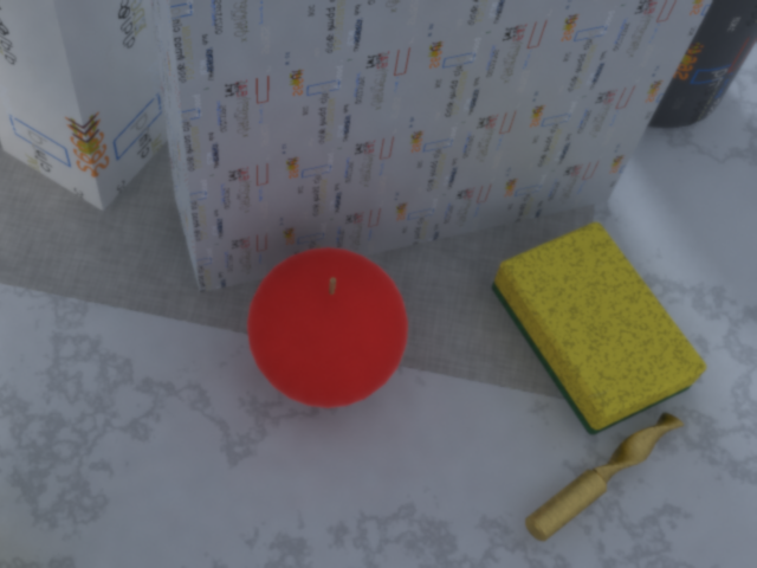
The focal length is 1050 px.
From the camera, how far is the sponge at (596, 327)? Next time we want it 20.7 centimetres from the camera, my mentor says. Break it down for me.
Physical size ≈ 9.0 cm
Edge pixels: (543, 244), (652, 406)
Apparent size = √((652 - 543)² + (406 - 244)²) = 195 px
Distance = focal length · physical size / apparent size = 1050 · 9.0 / 195 = 48.5 cm
